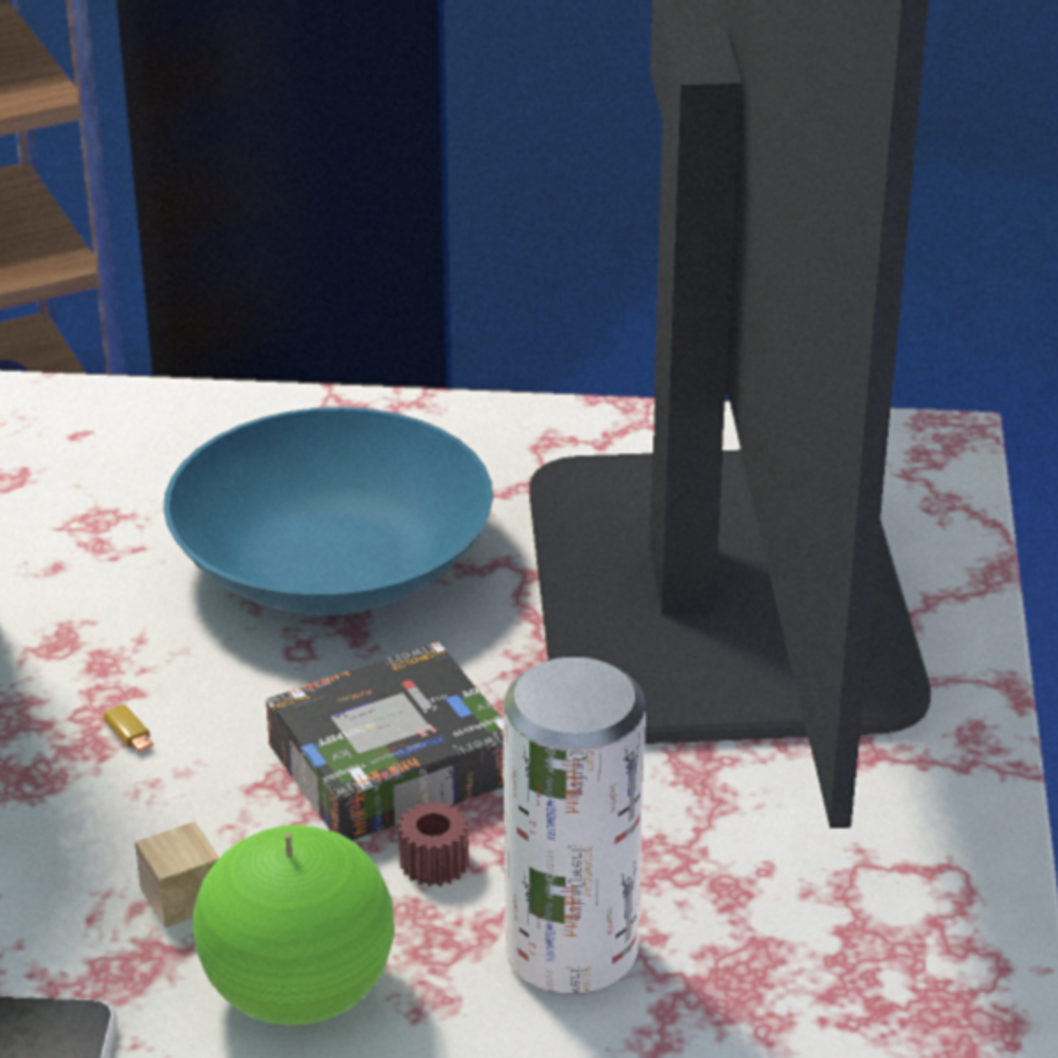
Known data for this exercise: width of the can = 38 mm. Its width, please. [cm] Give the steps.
Physical size ≈ 3.8 cm (given)
No estimate is needed, so the answer is 3.8 cm.
